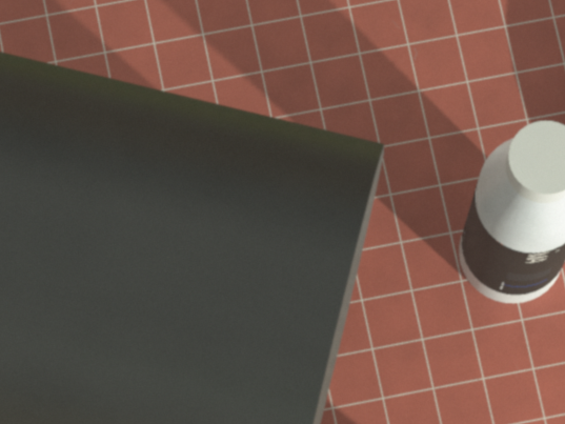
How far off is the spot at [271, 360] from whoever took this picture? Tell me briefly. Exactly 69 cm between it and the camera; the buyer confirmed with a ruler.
Depth: 69 cm.
